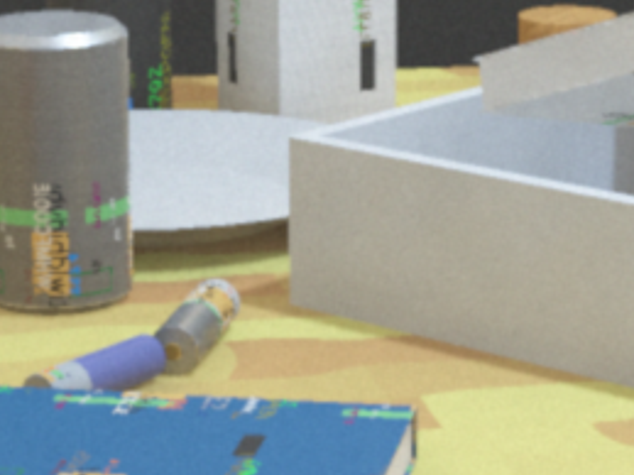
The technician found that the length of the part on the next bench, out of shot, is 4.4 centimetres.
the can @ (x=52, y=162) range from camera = 122.2 centimetres
